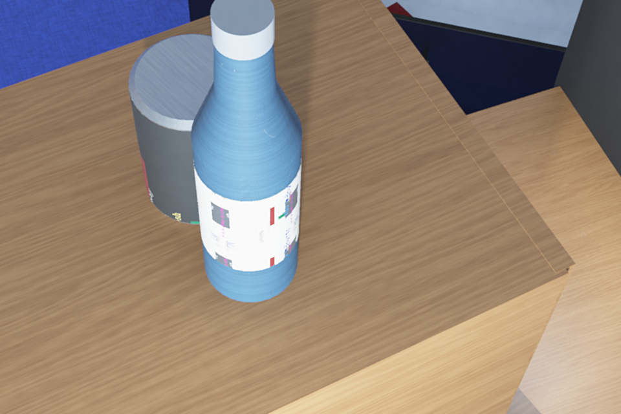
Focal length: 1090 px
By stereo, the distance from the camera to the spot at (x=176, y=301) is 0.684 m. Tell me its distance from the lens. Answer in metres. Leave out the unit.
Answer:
0.684
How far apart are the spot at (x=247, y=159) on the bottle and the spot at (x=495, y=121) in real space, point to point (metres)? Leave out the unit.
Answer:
0.968
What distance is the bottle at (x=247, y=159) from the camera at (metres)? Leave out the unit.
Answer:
0.563
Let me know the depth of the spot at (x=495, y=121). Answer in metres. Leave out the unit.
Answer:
1.483
